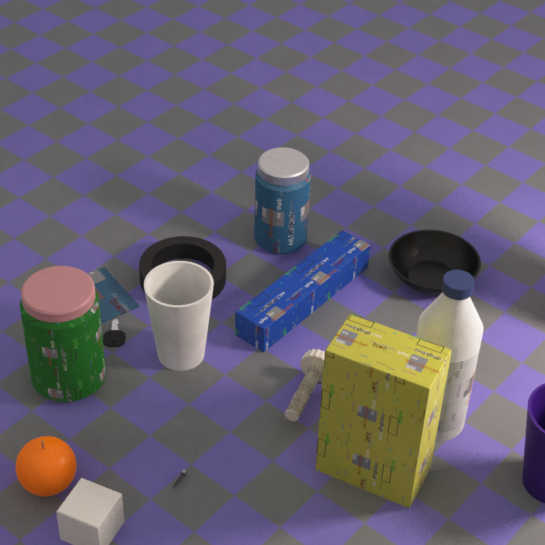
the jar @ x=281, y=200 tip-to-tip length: 0.13 m
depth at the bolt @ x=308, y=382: 1.27 m
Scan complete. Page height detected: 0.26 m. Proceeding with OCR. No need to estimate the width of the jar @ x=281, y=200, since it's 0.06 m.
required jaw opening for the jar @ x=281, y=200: 0.06 m
